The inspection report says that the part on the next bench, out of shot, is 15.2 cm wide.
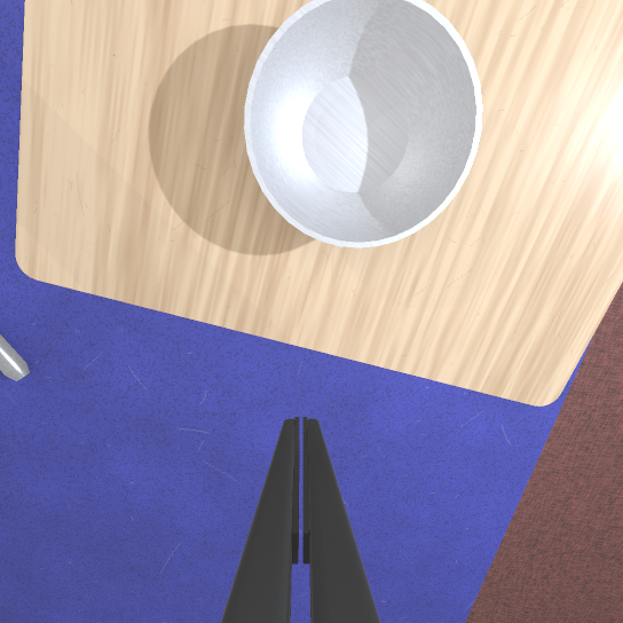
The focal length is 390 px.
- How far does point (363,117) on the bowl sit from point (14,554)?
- 43.5 cm
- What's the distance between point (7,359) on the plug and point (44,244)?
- 8.2 cm
